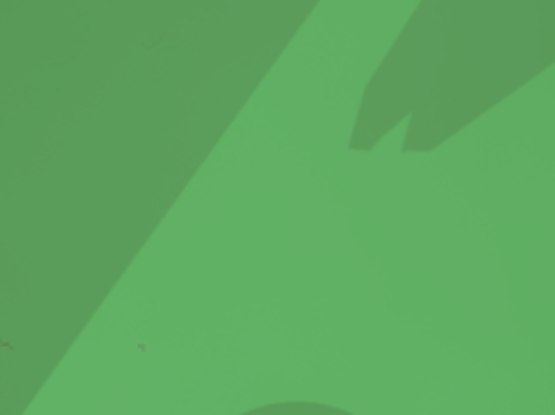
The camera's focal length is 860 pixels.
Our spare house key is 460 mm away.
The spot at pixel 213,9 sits 177 mm from the camera.
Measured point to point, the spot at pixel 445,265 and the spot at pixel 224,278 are 43 mm apart.
